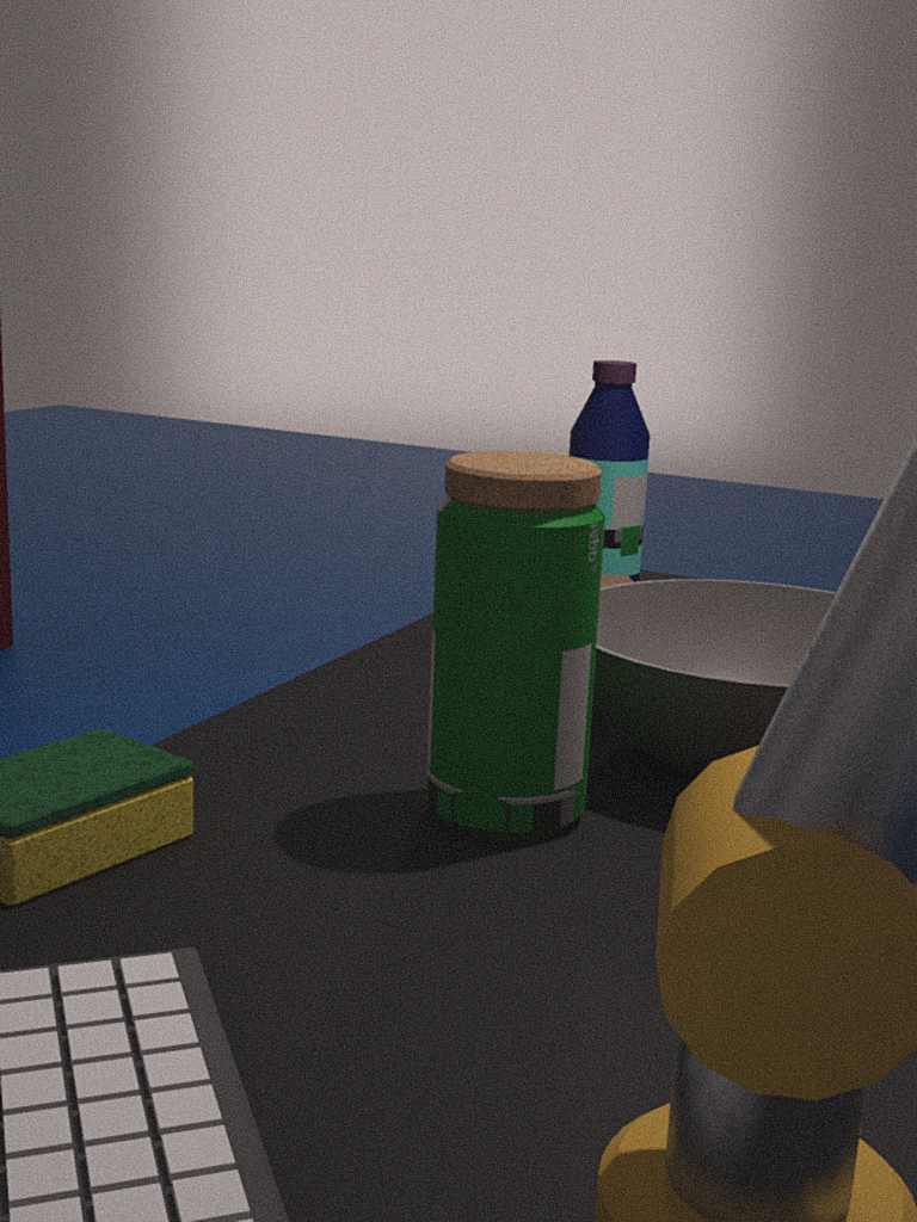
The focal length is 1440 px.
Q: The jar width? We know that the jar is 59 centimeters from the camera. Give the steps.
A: Distance = 59.0 cm (from the question)
Opposite edges: (432, 640), (594, 649)
Size in the image = √((594 - 432)² + (649 - 640)²) = 162 px
Real size = distance × size in the image / focal length = 59.0 × 162 / 1440 = 6.6 cm
